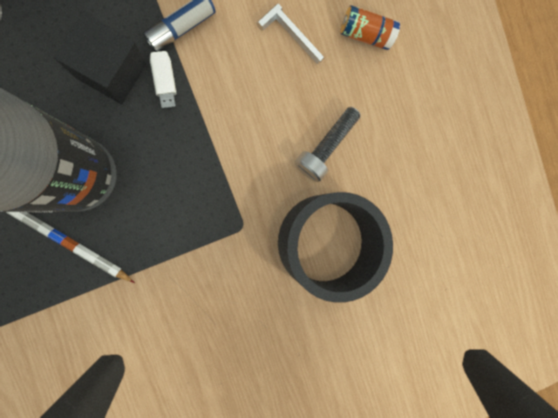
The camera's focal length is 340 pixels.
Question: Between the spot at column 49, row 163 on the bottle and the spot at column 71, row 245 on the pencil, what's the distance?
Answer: 127 mm.

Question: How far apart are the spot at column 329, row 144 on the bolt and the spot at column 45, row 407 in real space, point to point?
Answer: 337 mm.

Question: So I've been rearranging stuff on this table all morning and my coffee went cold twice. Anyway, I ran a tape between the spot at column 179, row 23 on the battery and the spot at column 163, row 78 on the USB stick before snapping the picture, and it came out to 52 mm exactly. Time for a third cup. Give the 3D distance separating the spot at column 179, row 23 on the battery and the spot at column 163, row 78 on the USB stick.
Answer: 52 mm.

